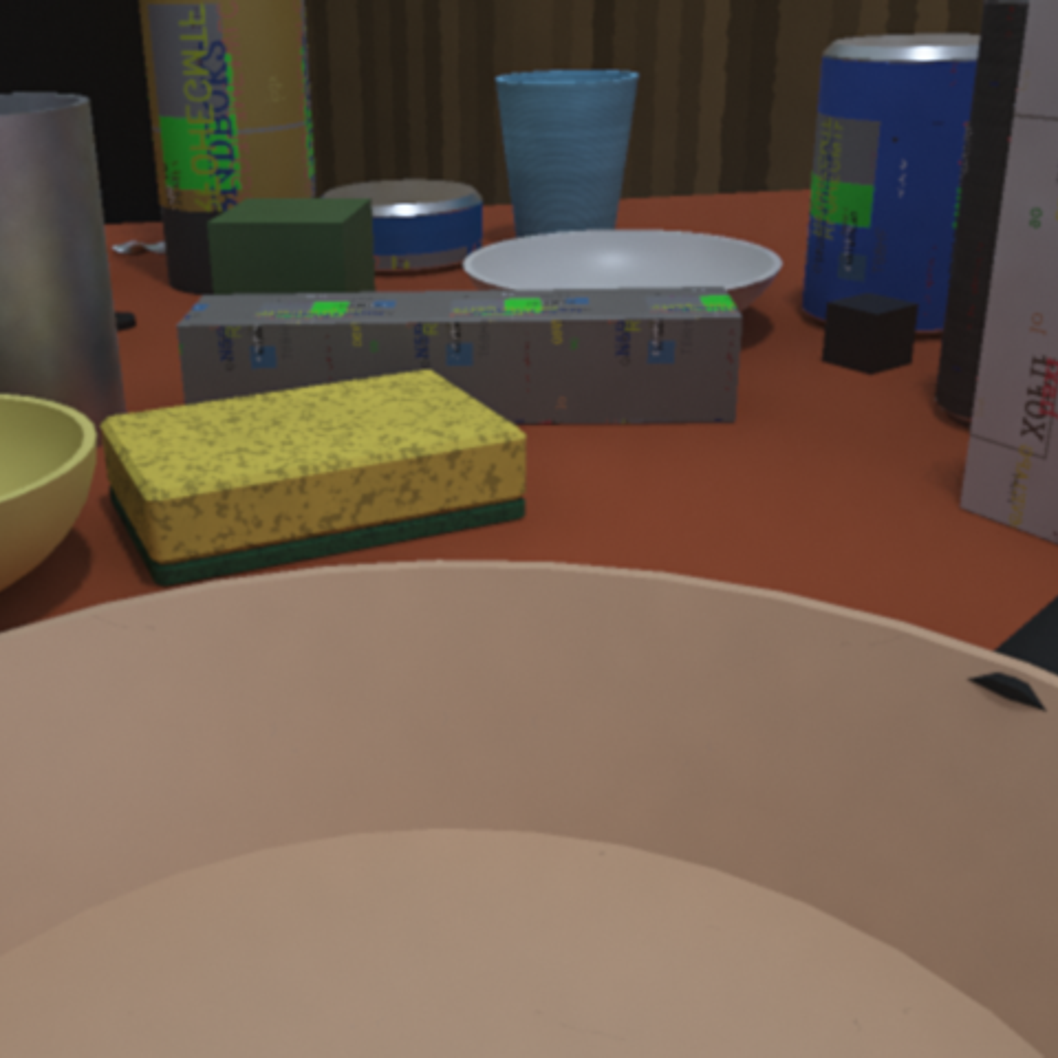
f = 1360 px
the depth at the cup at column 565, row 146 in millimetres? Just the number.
673
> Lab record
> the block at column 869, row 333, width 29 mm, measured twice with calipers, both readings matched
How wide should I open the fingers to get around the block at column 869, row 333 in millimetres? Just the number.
29
